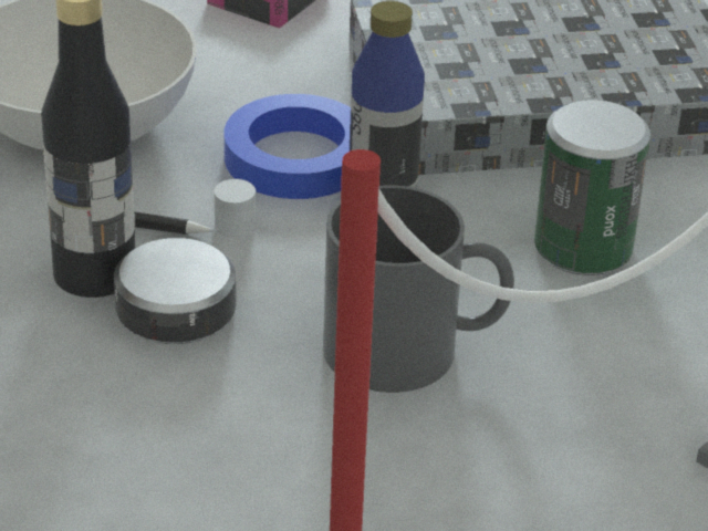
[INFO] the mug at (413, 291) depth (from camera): 1.3 metres.
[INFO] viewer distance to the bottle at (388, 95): 1.4 metres.
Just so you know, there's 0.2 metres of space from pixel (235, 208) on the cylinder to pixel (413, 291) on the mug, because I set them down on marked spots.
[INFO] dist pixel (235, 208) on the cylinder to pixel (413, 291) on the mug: 0.2 metres.
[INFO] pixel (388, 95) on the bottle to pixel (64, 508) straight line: 0.4 metres.
